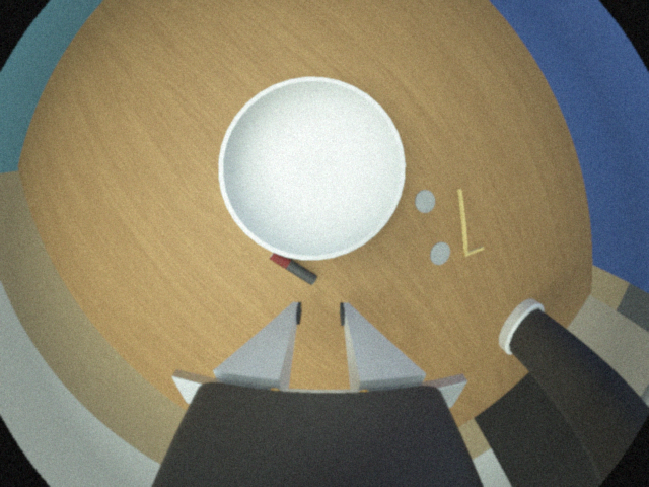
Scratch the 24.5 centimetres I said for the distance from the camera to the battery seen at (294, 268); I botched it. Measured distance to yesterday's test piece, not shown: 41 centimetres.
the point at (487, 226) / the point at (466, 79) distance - 15.7 centimetres
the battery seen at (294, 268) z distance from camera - 19 centimetres
